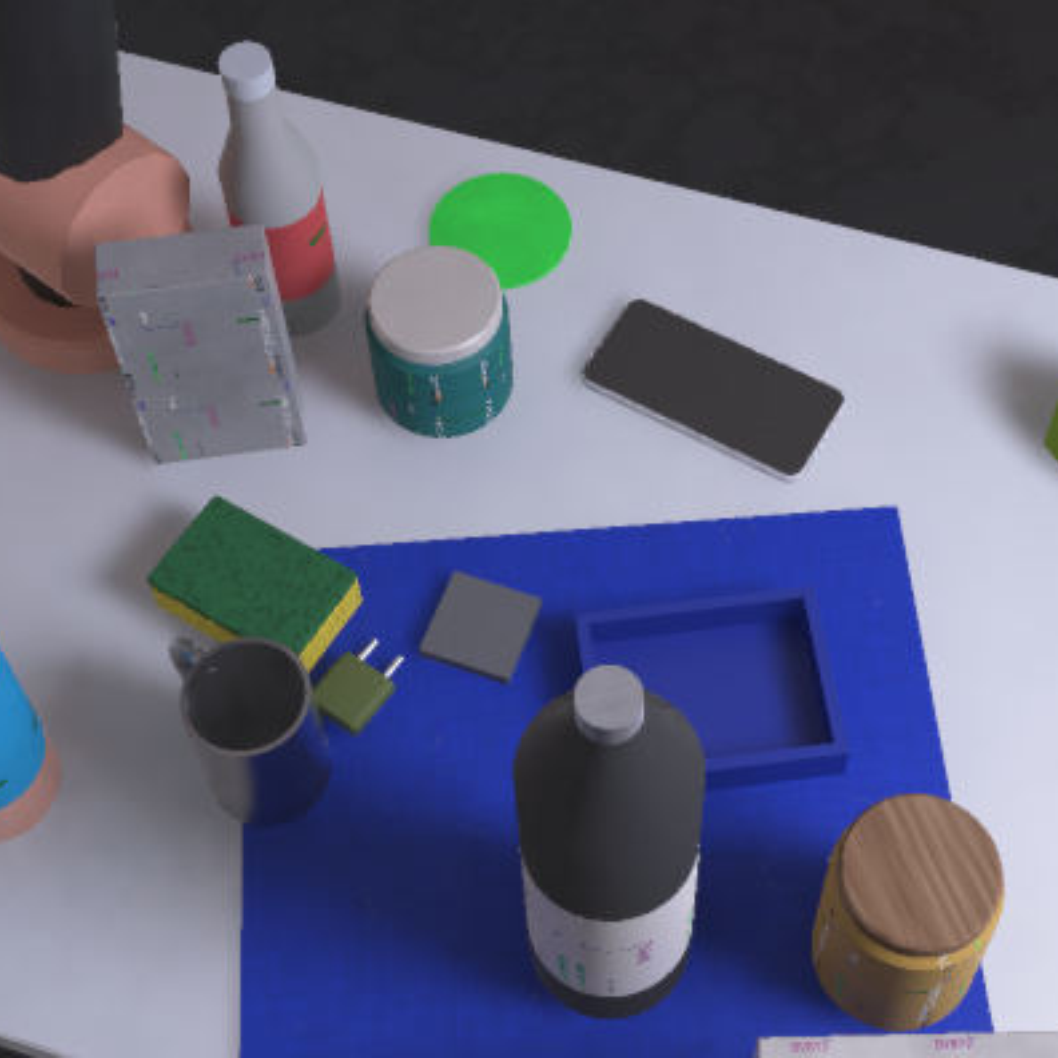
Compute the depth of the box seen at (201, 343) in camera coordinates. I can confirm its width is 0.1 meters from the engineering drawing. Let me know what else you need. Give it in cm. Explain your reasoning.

Actual size = 10.0 cm (from the question)
Edge pixels: (118, 355), (287, 332)
Apparent size = √((287 − 118)² + (355 − 332)²) = 171 px
Focal length ≈ 2100 px
Distance = focal length × actual size / apparent size = 2100 × 10.0 / 171 = 122.8 cm
